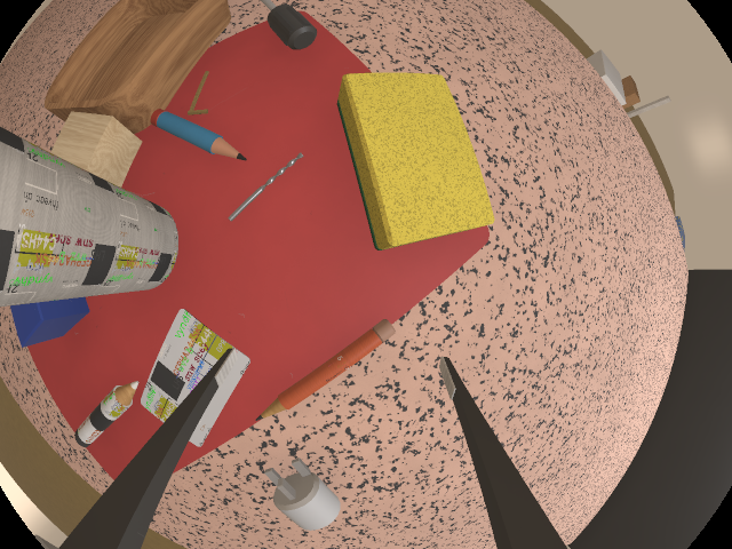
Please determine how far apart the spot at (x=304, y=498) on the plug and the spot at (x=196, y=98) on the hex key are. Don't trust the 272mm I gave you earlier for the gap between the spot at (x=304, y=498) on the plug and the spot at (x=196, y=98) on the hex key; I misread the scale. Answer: 269mm
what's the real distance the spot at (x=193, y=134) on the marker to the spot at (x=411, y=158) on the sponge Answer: 129mm
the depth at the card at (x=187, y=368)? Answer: 129mm
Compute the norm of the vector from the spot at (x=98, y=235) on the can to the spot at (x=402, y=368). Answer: 173mm
